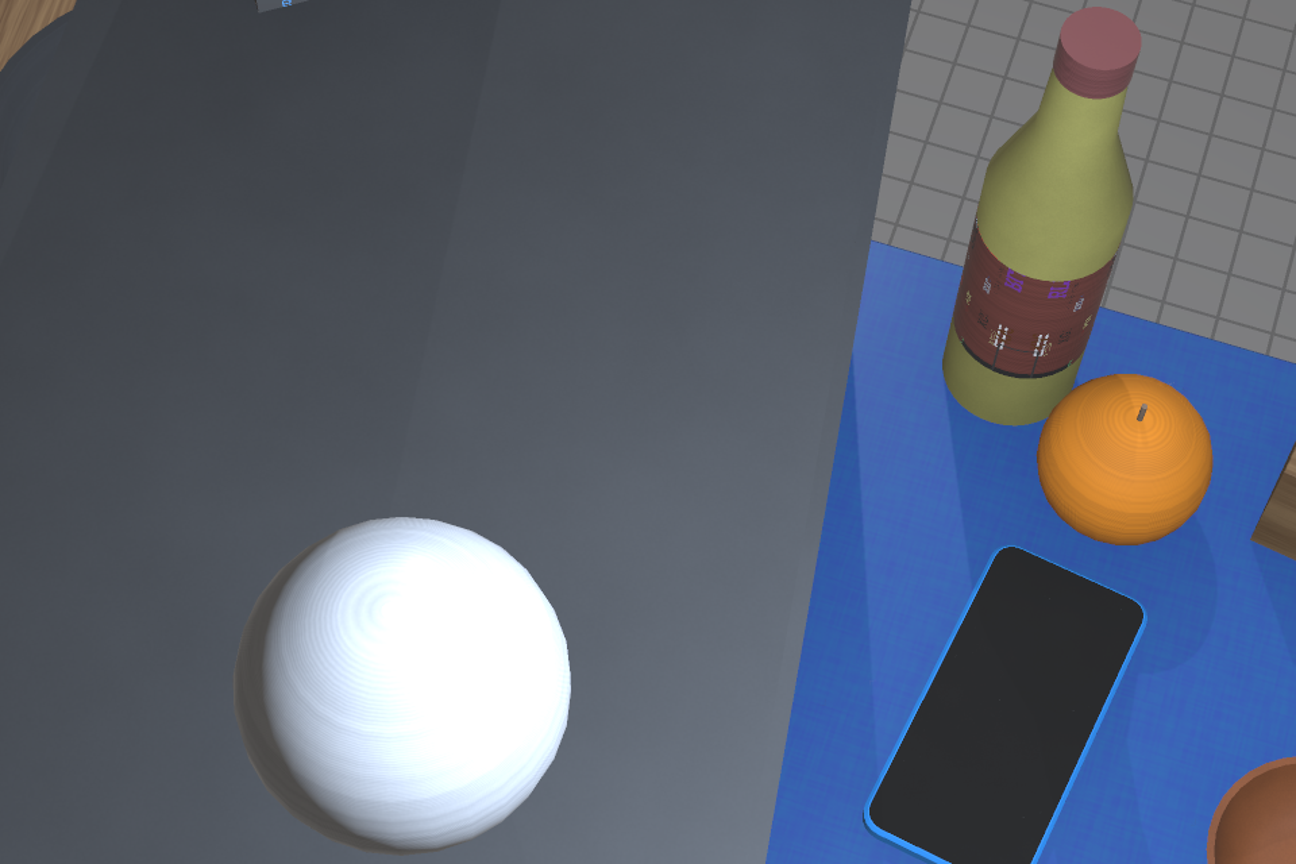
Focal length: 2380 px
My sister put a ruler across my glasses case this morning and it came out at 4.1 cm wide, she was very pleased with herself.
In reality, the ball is 6.9 cm wide.
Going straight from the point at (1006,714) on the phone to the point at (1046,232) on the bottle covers 20 cm.
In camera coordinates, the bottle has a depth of 93.9 cm.
